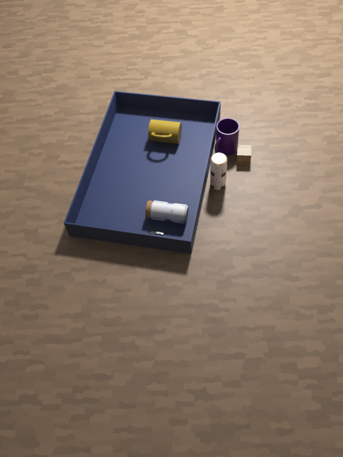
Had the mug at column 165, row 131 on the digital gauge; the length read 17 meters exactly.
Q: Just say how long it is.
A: I think there's been a mix-up: it looks like 0.12 meters, not 17 meters.
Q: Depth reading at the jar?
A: Close to 1.53 meters.
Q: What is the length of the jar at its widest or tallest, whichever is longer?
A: It measures roughly 0.13 meters.
